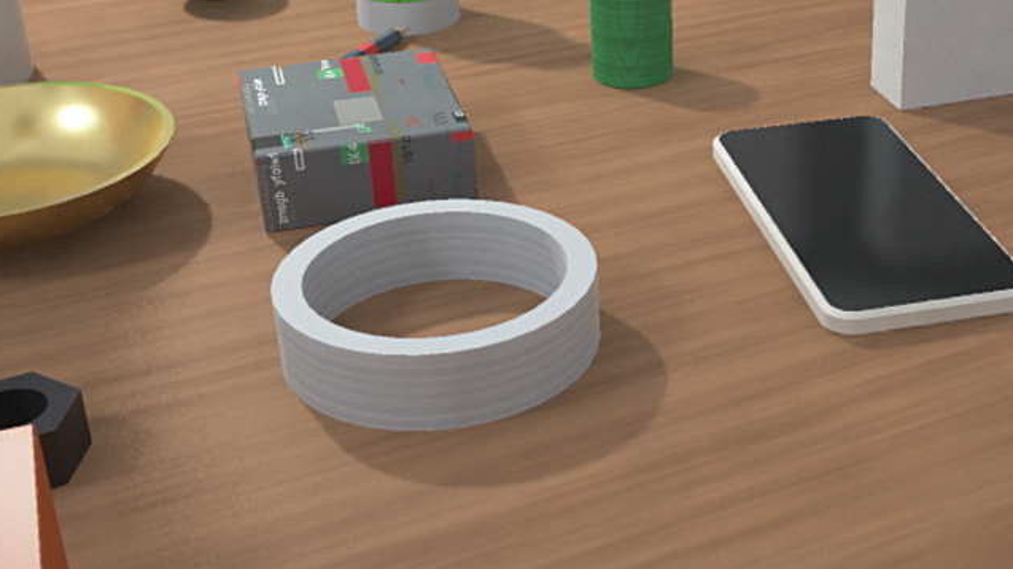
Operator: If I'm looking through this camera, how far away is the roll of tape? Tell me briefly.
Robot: Depth: 16.6 in.
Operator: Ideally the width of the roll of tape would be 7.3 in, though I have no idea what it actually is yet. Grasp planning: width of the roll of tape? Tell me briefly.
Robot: 3.4 in or so.
